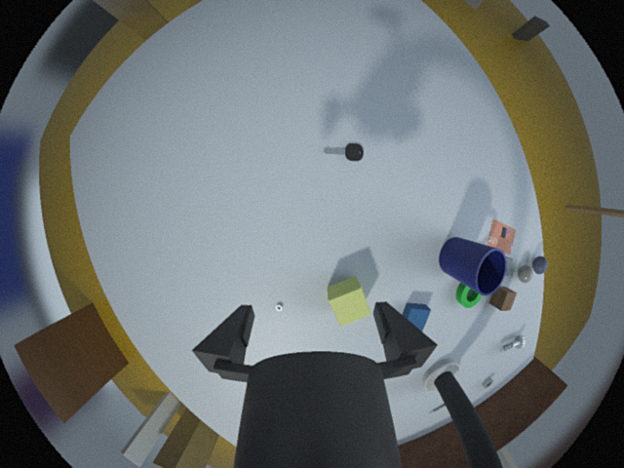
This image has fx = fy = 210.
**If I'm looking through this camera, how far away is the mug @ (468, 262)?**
21.8 cm

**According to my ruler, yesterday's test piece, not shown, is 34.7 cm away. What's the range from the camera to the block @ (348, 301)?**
26.1 cm

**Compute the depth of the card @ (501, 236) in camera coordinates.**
28.3 cm

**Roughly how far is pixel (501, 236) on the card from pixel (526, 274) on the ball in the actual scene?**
11.2 cm

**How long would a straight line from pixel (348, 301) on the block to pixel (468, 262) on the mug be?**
17.1 cm

